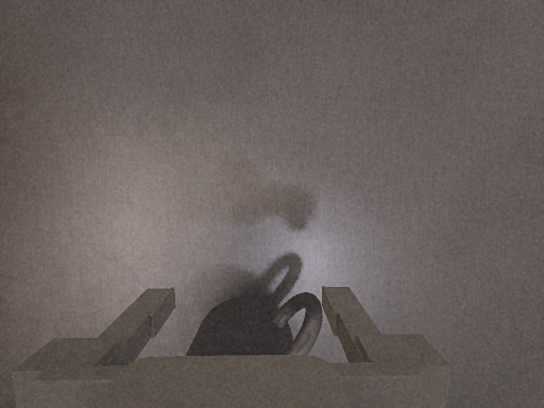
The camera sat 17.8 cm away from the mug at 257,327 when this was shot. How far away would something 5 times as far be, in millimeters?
890
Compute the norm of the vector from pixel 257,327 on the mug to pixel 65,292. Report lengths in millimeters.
156
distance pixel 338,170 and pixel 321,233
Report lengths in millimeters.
49
